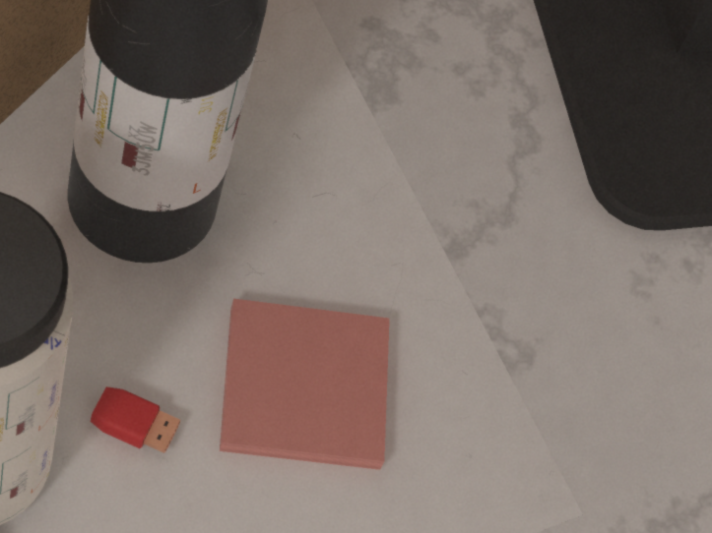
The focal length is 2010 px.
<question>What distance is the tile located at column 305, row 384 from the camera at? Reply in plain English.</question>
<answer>Roughly 76.9 cm from the viewpoint.</answer>
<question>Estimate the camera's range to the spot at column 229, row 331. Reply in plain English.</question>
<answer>77.8 cm, roughly.</answer>
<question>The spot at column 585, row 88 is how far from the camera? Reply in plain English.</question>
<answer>Looks like 86.2 cm.</answer>
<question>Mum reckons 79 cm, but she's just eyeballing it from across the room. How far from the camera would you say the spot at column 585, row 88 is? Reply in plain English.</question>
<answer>The depth is 86.2 cm.</answer>
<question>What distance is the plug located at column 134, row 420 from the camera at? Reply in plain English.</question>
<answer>It's about 74.6 cm away.</answer>
